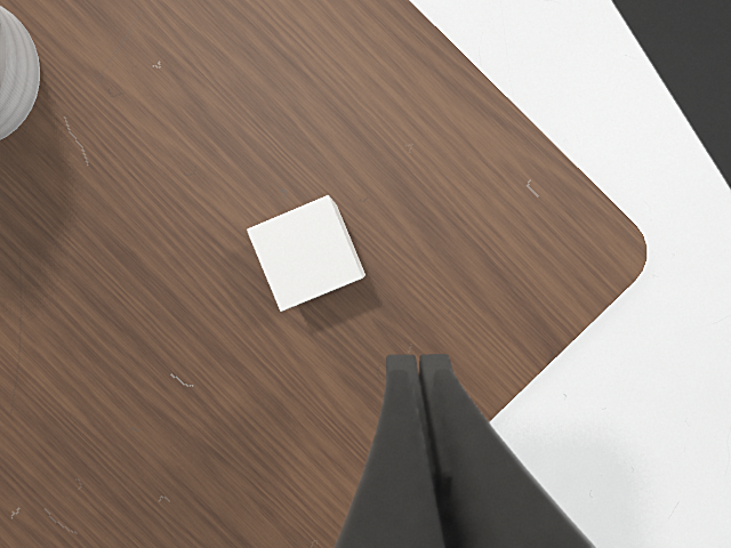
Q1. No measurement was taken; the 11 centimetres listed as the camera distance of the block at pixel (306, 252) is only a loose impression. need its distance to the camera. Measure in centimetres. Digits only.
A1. 13.9

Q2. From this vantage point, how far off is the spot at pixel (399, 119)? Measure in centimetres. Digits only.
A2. 16.3

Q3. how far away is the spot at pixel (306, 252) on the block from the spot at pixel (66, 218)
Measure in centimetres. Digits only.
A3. 9.7

